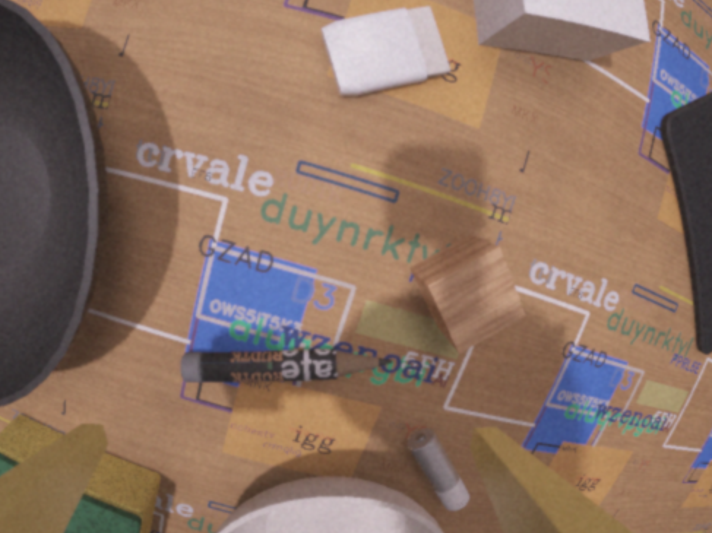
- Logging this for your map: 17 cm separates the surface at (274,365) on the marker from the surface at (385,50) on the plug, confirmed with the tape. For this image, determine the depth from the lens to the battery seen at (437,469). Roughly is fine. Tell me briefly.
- Depth: 24 cm.
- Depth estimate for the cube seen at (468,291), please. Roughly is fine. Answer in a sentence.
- The camera is 20 cm from the cube seen at (468,291).
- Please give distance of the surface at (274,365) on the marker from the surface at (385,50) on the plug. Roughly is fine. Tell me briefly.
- 17 cm
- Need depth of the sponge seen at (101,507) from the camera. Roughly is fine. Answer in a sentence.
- The depth is 19 cm.
